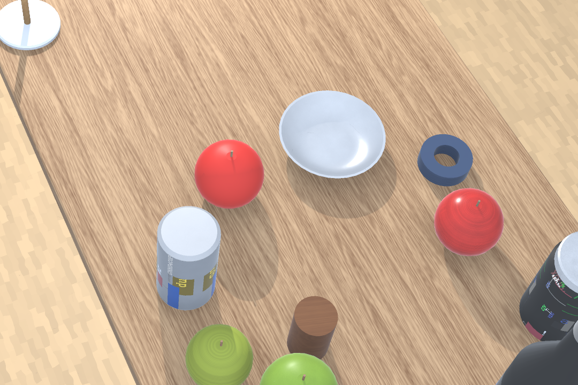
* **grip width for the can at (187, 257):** 2.5 in.
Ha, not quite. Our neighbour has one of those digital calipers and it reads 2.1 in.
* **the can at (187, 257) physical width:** 2.1 in.
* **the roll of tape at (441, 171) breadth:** 2.1 in.
